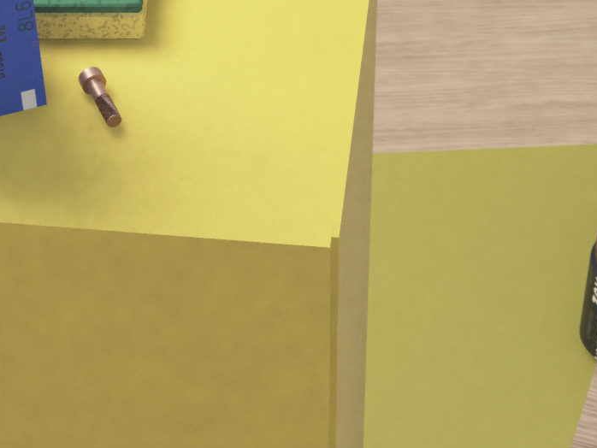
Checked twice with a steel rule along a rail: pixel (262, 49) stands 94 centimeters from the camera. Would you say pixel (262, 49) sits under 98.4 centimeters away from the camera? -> yes
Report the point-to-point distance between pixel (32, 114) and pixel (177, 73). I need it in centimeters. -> 6.8
